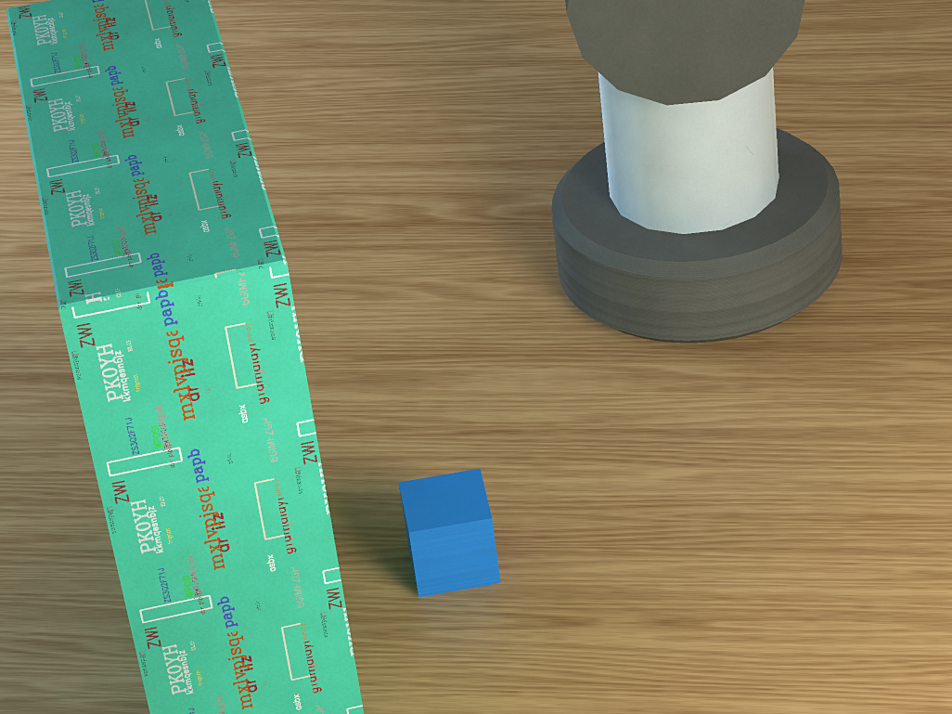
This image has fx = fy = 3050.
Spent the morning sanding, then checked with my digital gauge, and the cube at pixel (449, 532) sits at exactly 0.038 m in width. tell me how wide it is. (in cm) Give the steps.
True span = 3.8 cm, as given
Answer: 3.8 cm
